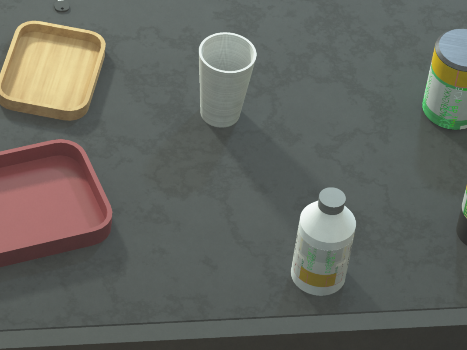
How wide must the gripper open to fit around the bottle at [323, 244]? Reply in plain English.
Roughly 0.2 ft.

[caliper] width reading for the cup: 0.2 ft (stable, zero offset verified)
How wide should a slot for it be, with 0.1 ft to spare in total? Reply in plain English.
It works out to 0.3 ft.

